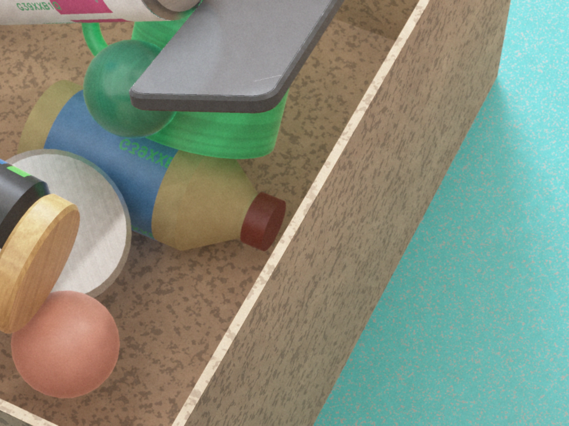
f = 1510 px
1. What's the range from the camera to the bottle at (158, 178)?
roughly 808 mm
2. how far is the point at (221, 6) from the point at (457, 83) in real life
roughly 152 mm
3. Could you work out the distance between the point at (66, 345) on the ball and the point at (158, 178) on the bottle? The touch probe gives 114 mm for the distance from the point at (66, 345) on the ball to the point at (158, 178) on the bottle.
114 mm
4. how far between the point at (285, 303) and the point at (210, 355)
roughly 178 mm
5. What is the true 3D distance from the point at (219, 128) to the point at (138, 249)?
roughly 97 mm
